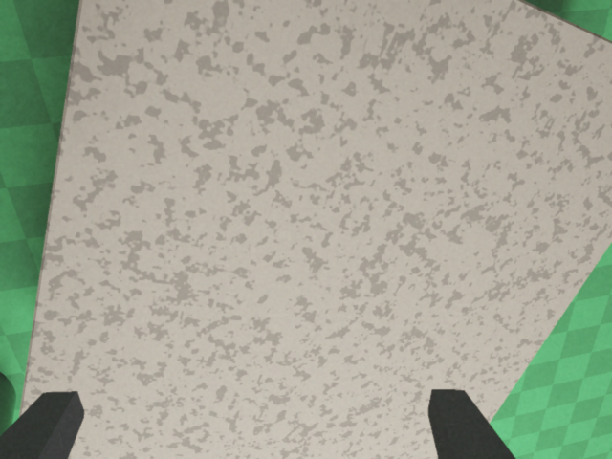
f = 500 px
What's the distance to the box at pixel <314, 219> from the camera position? approx. 164 mm
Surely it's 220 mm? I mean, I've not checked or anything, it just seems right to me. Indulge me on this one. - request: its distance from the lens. approx. 164 mm
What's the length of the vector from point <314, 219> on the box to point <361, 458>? approx. 131 mm
